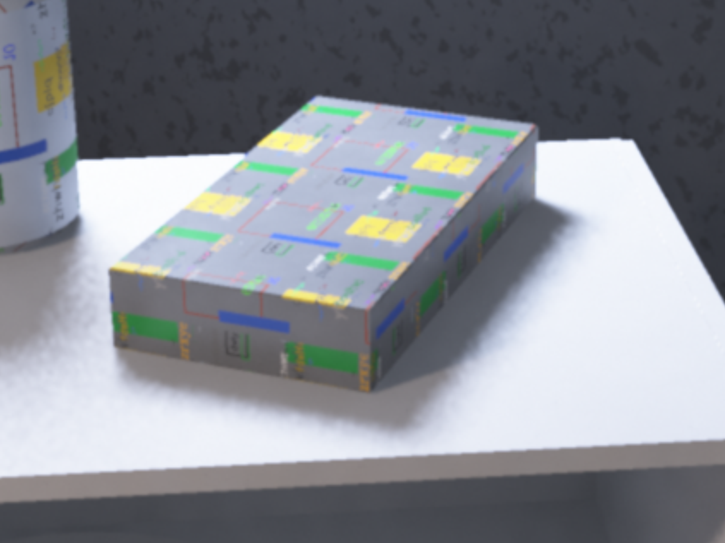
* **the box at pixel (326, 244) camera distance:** 32 inches
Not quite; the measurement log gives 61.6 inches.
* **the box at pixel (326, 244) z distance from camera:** 61.6 inches
